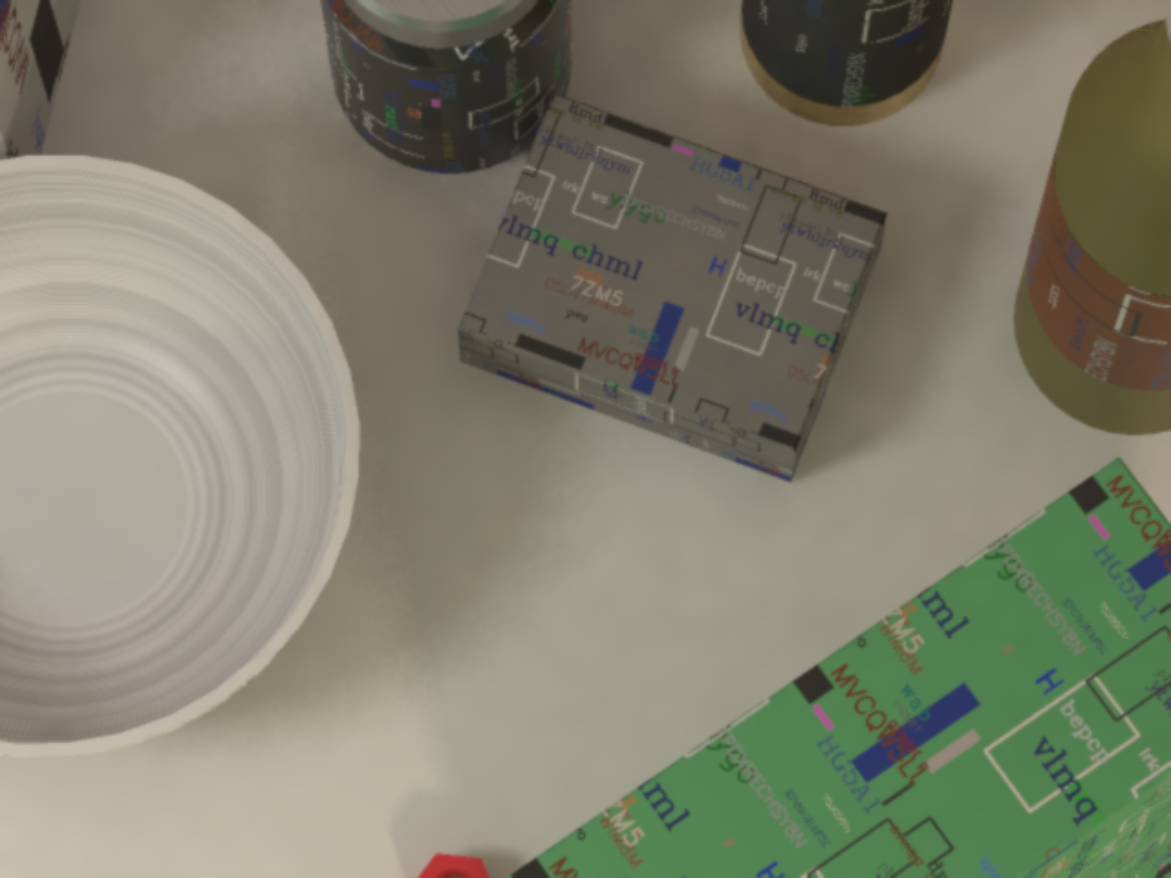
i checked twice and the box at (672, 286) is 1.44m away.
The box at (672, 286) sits 1.44m from the camera.
